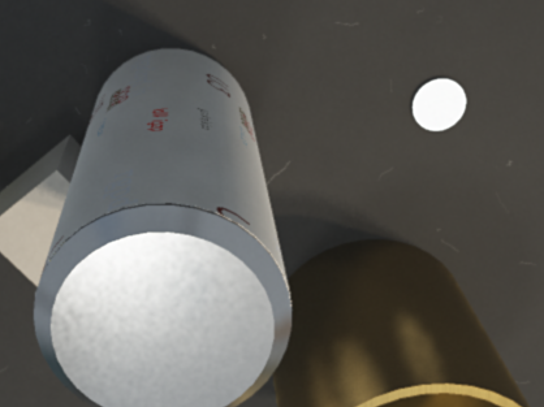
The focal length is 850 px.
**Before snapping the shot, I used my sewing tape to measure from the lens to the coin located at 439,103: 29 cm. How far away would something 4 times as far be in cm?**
116 cm.

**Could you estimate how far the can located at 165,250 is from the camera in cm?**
16 cm.

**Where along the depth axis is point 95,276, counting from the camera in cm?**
16 cm.

